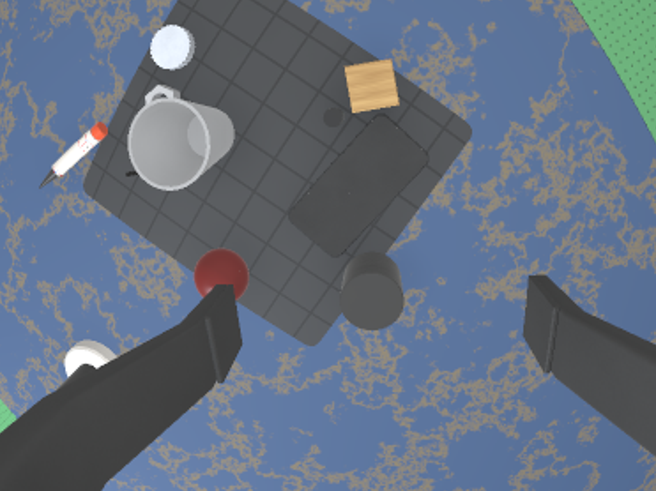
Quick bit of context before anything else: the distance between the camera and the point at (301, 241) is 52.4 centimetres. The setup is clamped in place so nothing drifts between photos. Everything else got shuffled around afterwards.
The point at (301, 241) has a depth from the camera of 52.4 centimetres.
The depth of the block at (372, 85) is 42.1 centimetres.
